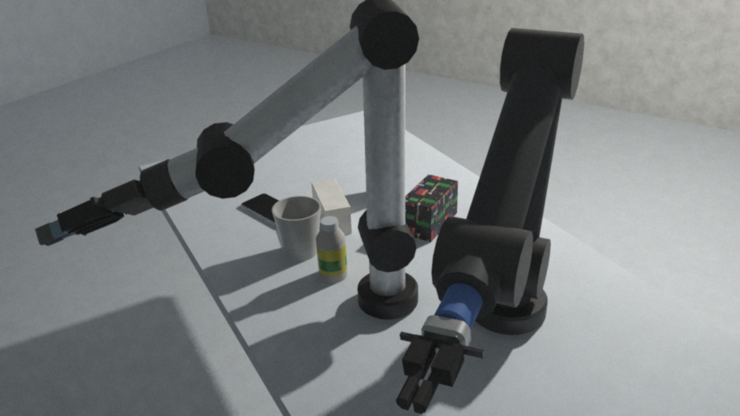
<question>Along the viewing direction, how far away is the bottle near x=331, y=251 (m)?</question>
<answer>1.164</answer>
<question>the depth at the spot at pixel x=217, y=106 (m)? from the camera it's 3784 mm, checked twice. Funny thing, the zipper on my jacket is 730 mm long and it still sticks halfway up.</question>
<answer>3.784</answer>
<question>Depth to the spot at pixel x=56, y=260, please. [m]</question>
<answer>2.492</answer>
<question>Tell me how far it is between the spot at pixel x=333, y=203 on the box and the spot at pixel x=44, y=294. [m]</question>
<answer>1.473</answer>
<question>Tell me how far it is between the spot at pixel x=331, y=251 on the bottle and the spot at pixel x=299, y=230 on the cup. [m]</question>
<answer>0.087</answer>
